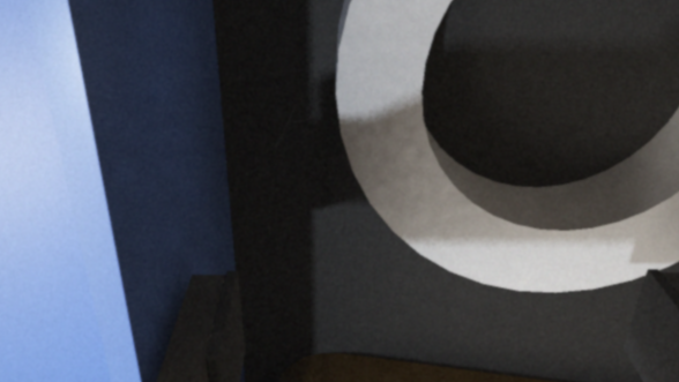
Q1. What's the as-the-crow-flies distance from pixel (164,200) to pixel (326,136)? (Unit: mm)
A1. 67mm

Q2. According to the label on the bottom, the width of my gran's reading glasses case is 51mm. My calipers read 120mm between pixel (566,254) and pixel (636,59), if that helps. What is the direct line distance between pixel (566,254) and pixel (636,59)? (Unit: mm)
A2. 120mm

